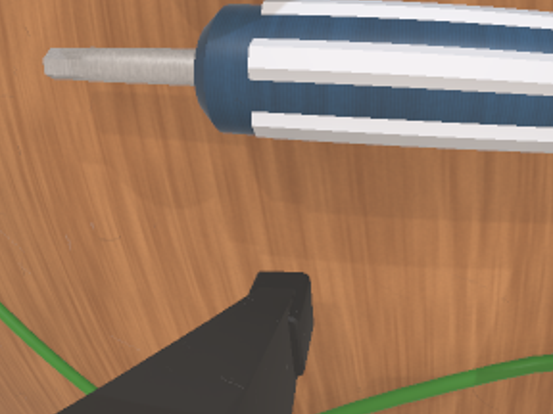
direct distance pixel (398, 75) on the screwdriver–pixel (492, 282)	2.4 inches
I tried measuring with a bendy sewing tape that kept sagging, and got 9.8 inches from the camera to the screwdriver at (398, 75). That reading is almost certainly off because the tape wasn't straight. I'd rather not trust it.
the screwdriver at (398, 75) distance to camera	2.4 inches
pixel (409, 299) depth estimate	4.2 inches
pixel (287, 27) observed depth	2.6 inches
